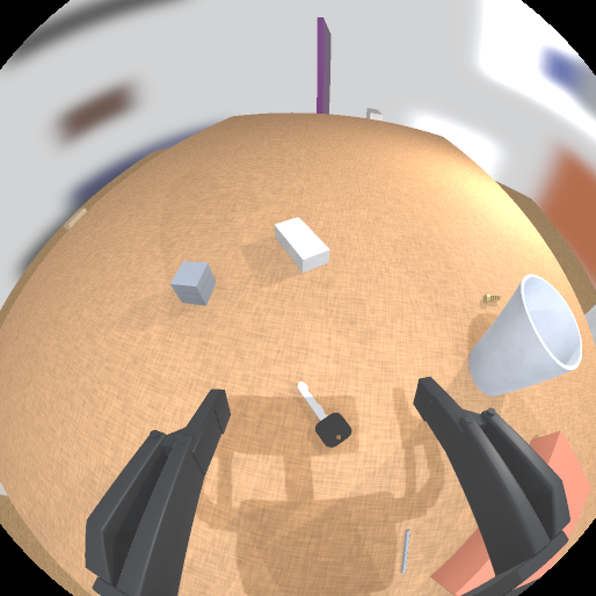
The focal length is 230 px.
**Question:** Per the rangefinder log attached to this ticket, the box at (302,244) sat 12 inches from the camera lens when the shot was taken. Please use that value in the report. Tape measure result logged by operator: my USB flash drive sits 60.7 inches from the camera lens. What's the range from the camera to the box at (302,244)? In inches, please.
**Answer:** 12

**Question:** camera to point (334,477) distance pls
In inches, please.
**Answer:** 6.5

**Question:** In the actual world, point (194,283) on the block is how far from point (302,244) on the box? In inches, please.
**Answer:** 5.8

